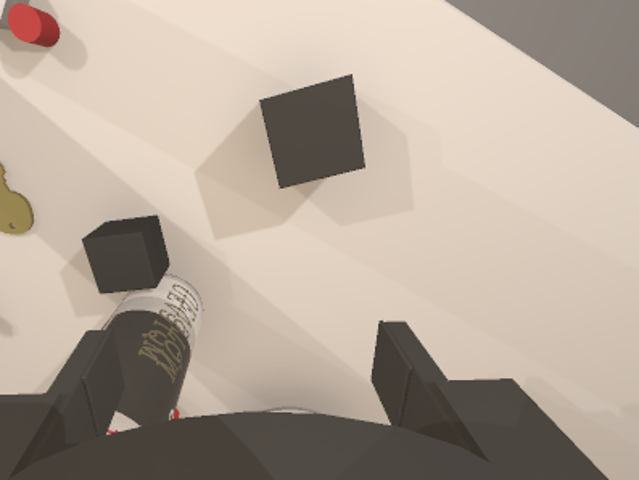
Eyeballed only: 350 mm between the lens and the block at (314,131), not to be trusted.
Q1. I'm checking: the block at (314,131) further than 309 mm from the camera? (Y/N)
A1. N.

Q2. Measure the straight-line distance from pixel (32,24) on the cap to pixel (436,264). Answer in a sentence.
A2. The 3D distance between pixel (32,24) on the cap and pixel (436,264) comes to 261 mm.

